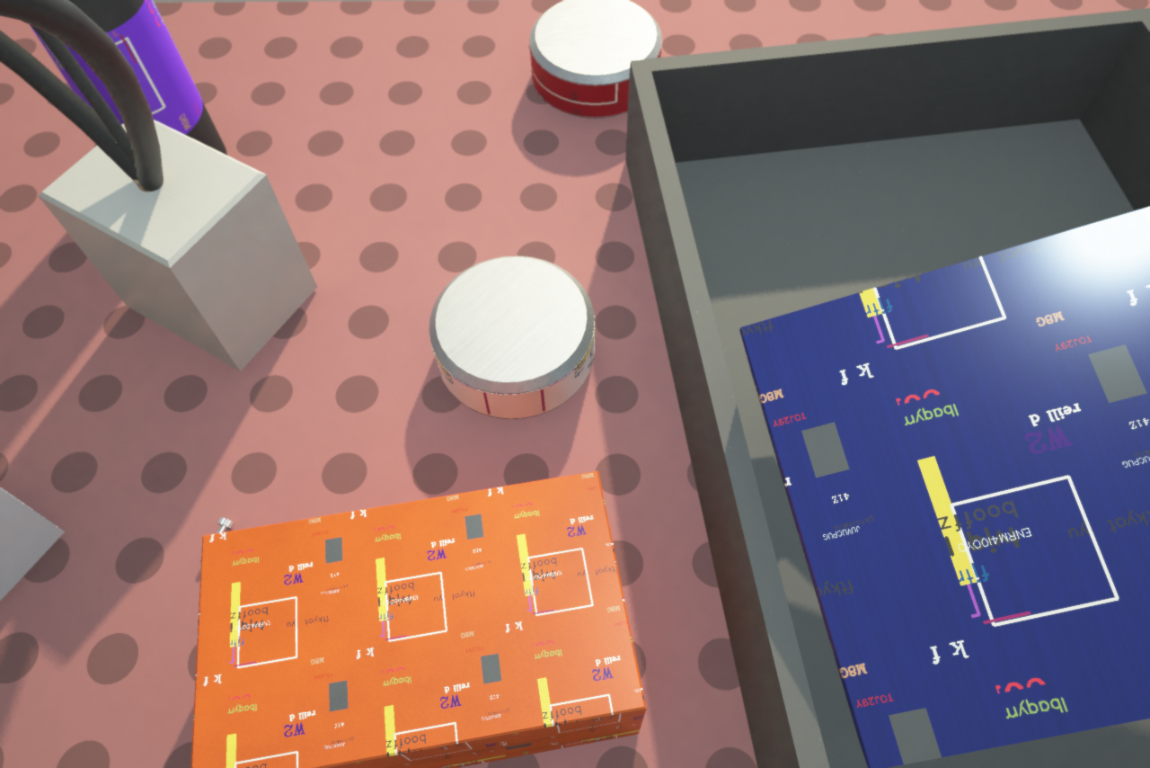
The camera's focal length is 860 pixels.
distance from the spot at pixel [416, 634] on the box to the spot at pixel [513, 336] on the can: 0.16 metres
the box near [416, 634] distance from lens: 0.33 metres
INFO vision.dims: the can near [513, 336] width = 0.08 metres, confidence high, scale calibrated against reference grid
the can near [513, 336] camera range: 0.42 metres
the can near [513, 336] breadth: 0.08 metres
